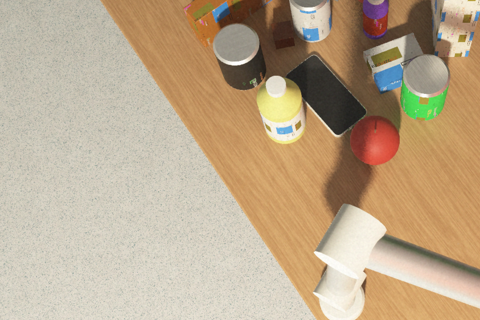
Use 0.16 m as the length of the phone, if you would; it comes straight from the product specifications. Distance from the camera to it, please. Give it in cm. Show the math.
Actual size = 16.0 cm (given)
Edge pixels: (298, 64), (354, 126)
Size in the image = sqrt((354 - 298)^2 + (126 - 64)^2) = 84 px
Focal length ≈ 850 px
Depth = focal length * actual size / size in the image = 850 * 16.0 / 84 = 161.9 cm
